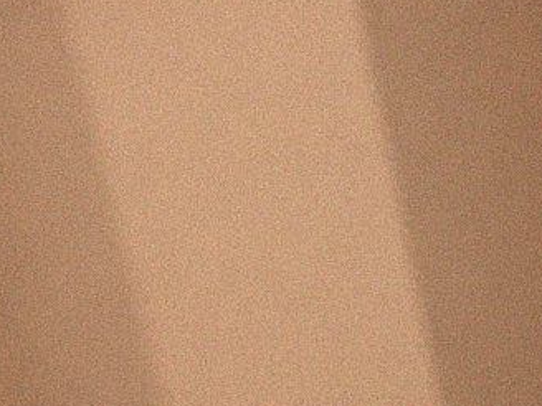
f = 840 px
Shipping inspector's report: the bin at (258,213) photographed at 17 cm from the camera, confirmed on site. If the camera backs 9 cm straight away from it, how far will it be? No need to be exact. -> 26 cm.
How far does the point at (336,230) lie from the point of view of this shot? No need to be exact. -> ~17 cm.
